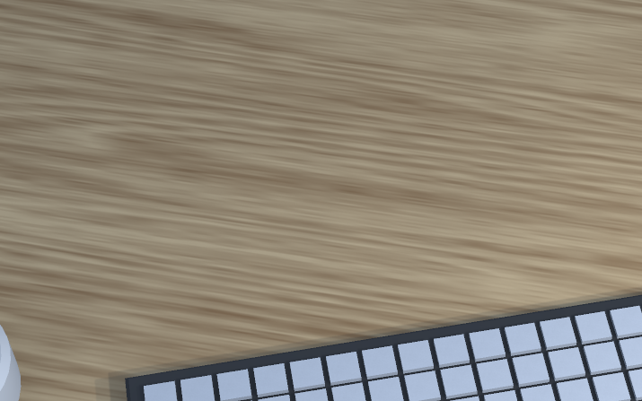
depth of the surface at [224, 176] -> ~983mm
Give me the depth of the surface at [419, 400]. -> ~870mm
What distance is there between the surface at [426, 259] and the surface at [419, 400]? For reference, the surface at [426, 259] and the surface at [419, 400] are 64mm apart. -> 64mm
